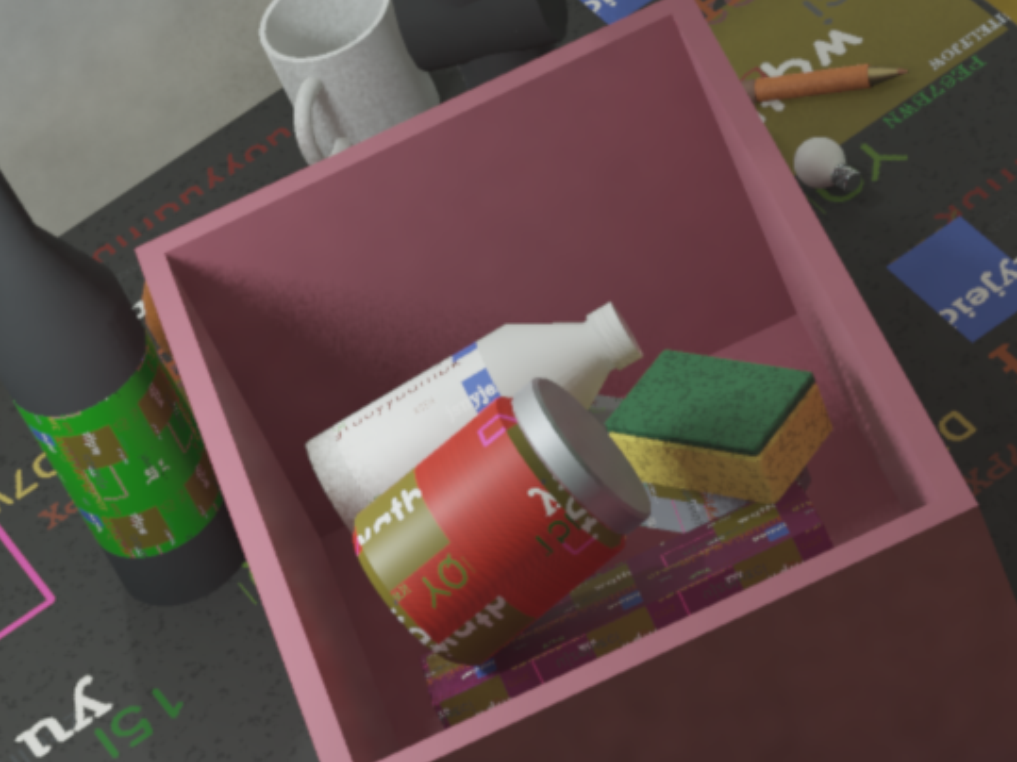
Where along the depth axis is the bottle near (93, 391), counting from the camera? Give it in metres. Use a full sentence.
Relative to the camera, the bottle near (93, 391) sits at a depth of 2.24 meters.
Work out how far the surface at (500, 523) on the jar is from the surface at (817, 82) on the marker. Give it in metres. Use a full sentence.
The vector from the surface at (500, 523) on the jar to the surface at (817, 82) on the marker has a length of 0.55 meters.
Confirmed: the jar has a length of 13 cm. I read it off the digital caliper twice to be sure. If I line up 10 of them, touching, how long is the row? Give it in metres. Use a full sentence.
It works out to 1.3 meters.
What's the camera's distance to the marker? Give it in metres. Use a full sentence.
Seen from the camera, the marker lies at a depth of 2.52 meters.
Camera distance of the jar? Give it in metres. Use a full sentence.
The jar sits 2.03 meters from the camera.
